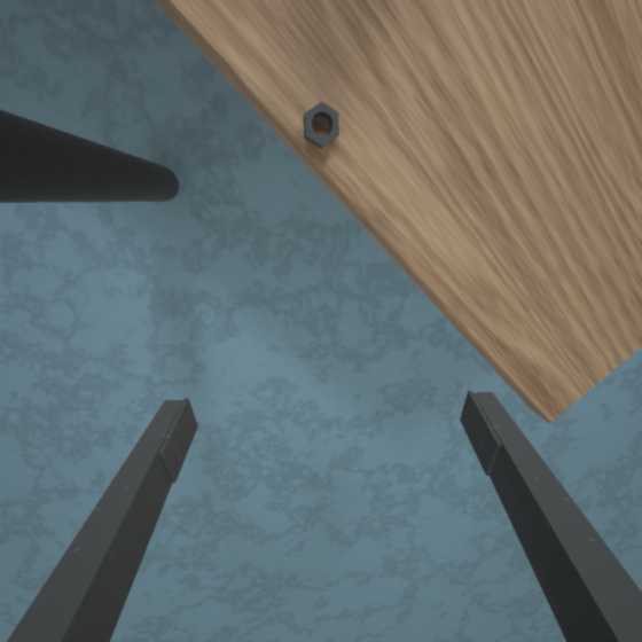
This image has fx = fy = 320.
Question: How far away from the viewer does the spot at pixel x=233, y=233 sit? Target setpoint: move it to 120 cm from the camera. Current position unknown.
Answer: ~92.9 cm.

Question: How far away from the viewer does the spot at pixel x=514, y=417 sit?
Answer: ~136.4 cm.

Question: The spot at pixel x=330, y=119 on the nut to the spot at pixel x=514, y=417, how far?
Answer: ~152.6 cm.

